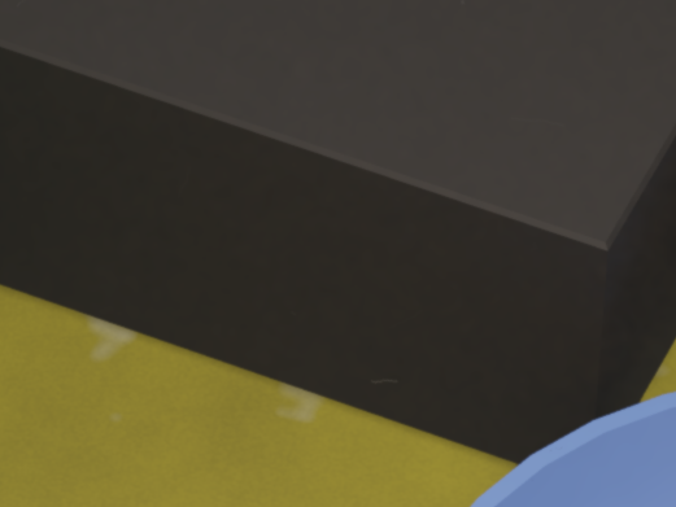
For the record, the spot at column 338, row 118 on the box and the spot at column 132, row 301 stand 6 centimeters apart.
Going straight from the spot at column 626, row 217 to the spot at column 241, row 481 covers 8 centimeters.
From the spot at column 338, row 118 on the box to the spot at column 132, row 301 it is 6 centimeters.
